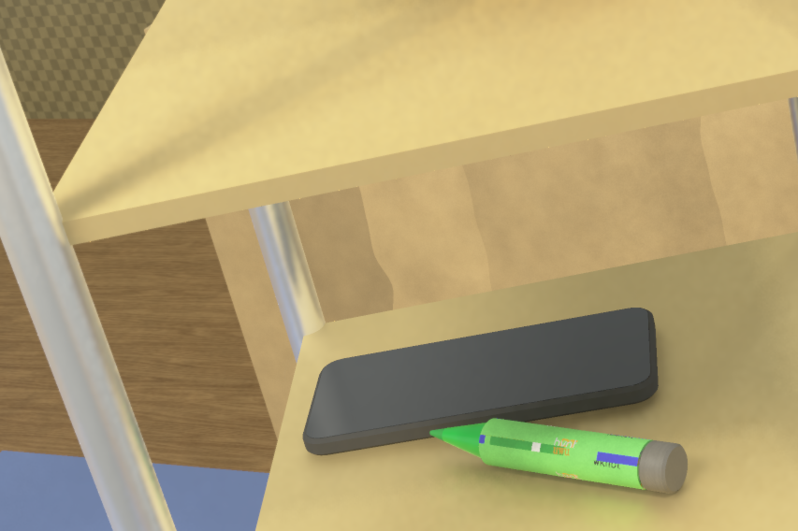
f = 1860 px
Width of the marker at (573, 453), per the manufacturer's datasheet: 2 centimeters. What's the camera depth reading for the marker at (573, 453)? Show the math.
Actual span ~ 2.0 cm (given)
Edge pixels: (555, 475), (562, 428)
Span in the image = sqrt((562 - 555)**2 + (475 - 428)**2) = 48 px
Depth = focal length * actual span / span in the image = 1860 * 2.0 / 48 = 77.5 cm
